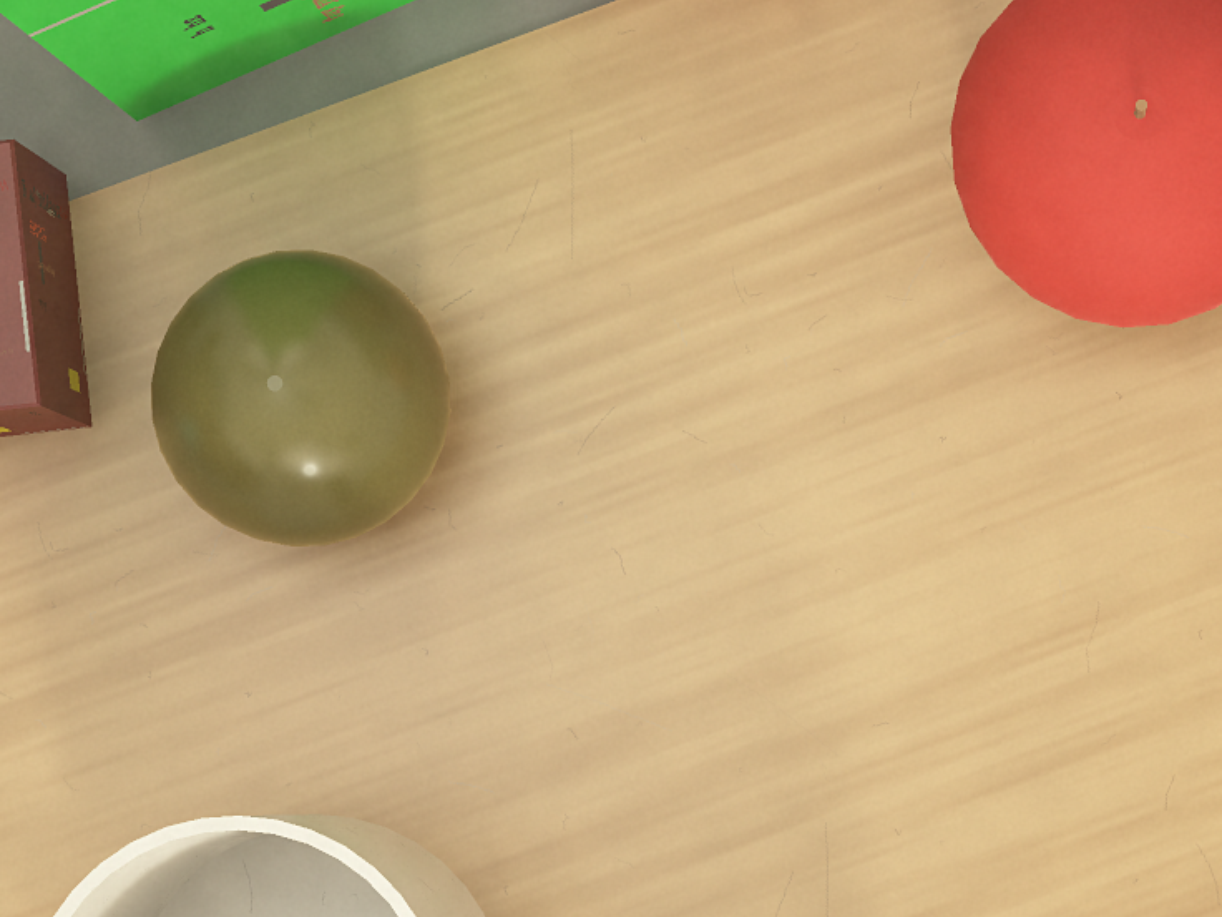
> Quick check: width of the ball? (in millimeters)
65 mm
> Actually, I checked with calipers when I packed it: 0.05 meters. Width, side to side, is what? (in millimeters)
50 mm
